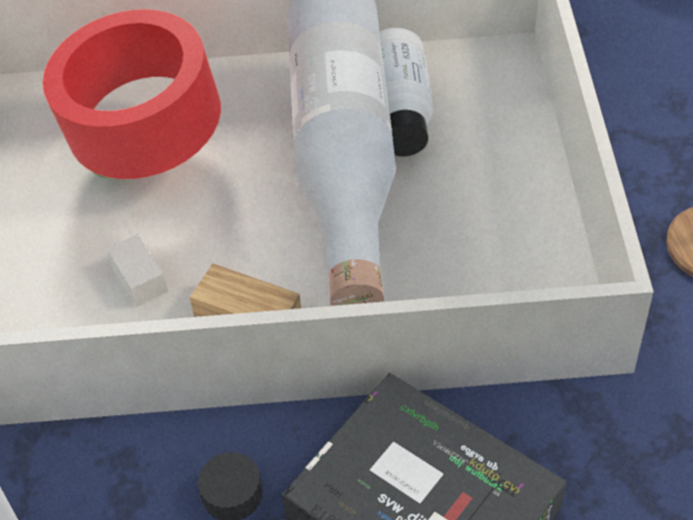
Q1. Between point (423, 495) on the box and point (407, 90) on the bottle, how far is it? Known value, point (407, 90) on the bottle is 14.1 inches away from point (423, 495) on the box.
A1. 14.1 inches

